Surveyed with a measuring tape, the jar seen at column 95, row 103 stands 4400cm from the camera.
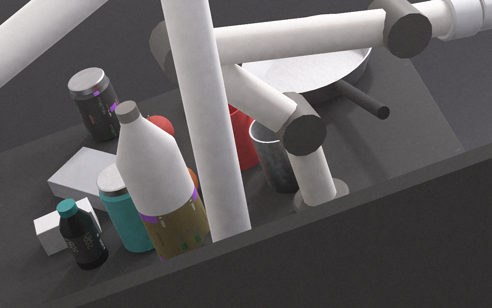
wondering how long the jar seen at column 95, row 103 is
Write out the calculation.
4400cm can't be right, so I'll go by the picture.
Depth ≈ 199.7 cm
Opposite edges: (81, 70), (114, 138)
Apparent span = √((114 − 81)² + (138 − 70)²) = 76 px
Focal length ≈ 1120 px
Physical span = depth × apparent span ÷ focal length = 199.7 × 76 ÷ 1120 = 13.6 cm
